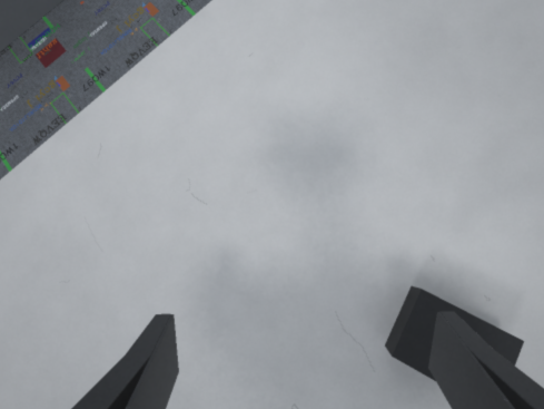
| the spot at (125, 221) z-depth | 19.2 cm. |
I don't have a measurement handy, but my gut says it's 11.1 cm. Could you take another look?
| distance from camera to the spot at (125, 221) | 19.2 cm. |
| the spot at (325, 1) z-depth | 19.5 cm. |
